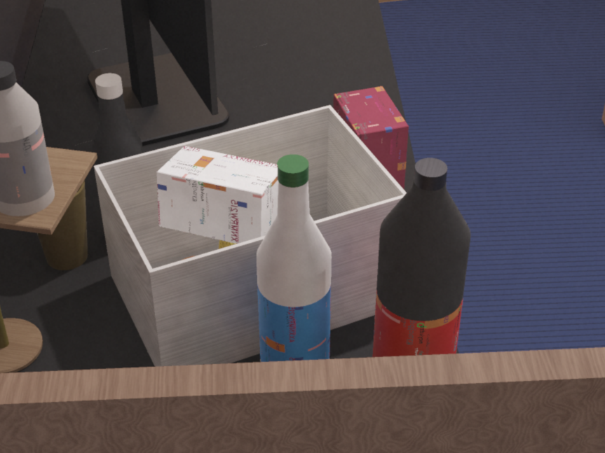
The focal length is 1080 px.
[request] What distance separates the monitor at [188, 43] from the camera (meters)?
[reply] About 1.363 m.
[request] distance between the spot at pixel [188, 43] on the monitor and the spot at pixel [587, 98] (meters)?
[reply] About 2.126 m.
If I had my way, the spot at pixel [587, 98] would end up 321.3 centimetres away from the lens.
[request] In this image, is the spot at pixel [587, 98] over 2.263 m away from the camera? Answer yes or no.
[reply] Yes.
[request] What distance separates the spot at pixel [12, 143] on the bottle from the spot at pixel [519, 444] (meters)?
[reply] About 0.598 m.
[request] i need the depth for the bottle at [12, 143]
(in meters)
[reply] About 0.98 m.
